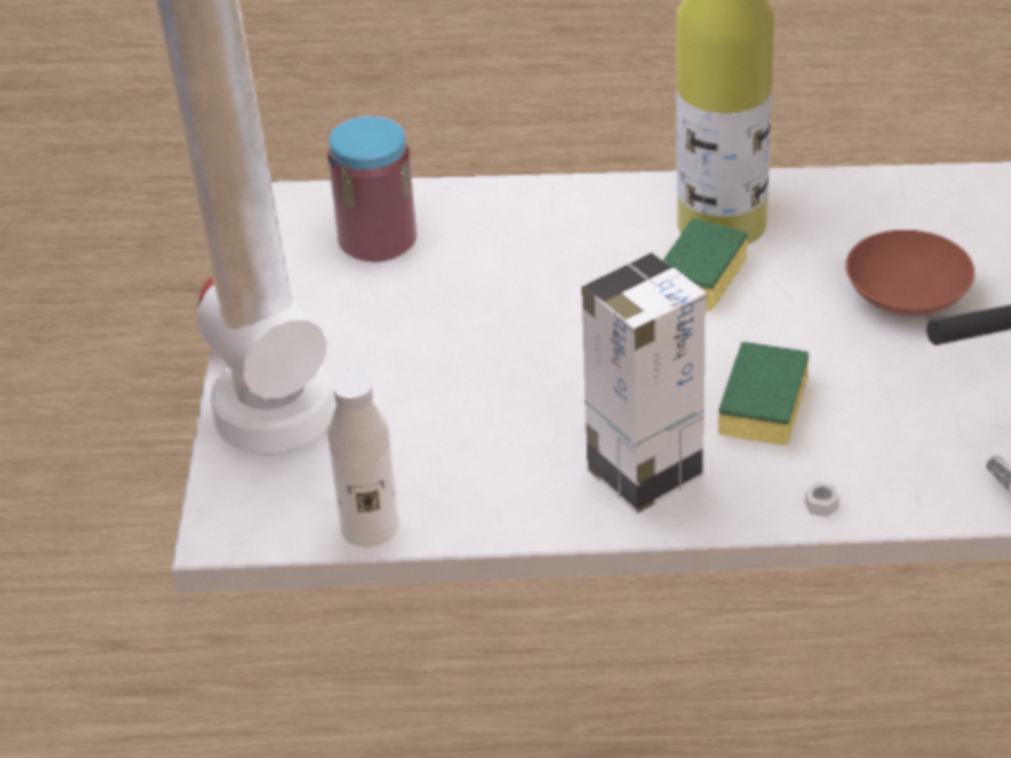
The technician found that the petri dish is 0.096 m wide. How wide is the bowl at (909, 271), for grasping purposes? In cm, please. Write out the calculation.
Depth ≈ 198.1 cm
Endpoints: (846, 272), (974, 272)
Size in pixels = 974 - 846 = 128 px
Focal length ≈ 2130 px
Physical size = depth * size in pixels / focal length = 198.1 * 128 / 2130 = 11.9 cm
